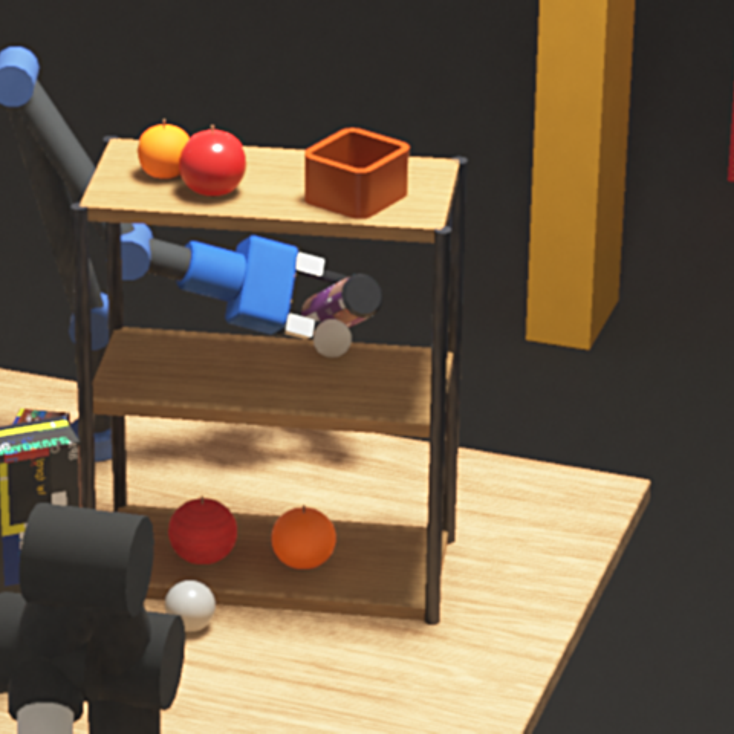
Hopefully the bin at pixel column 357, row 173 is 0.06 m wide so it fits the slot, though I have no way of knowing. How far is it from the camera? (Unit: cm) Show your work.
Physical span ≈ 11.1 cm
Edge pixels: (305, 174), (407, 174)
Span in pixels = 407 - 305 = 102 px
Focal length ≈ 3270 px
Distance from the camera = focal length * physical span / span in pixels = 3270 * 11.1 / 102 = 355.9 cm
